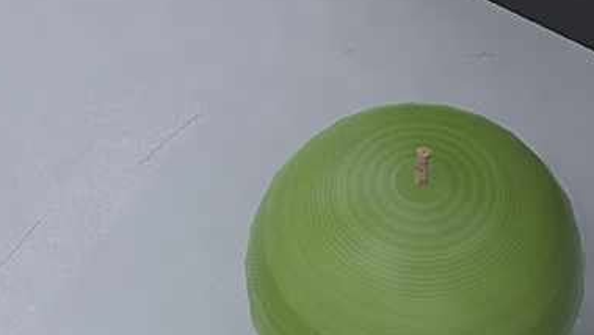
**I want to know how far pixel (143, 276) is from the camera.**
The camera depth at pixel (143, 276) is 40.9cm.

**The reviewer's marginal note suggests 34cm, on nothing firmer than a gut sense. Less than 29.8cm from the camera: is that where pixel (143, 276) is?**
No

